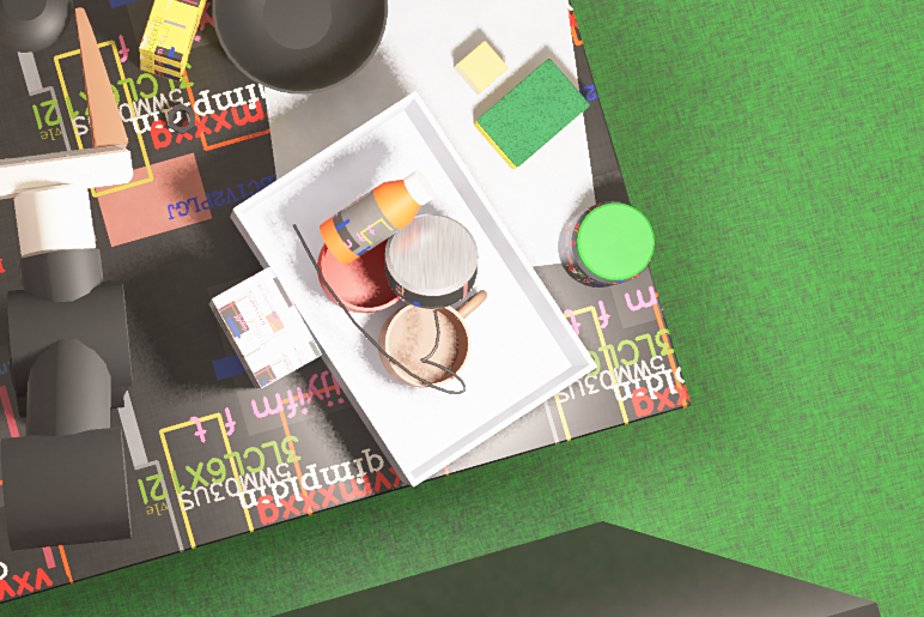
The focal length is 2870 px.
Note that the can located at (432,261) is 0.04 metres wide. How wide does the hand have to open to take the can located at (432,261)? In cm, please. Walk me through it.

Physical size = 4.0 cm (given)
No estimate is needed, so the answer is 4.0 cm.
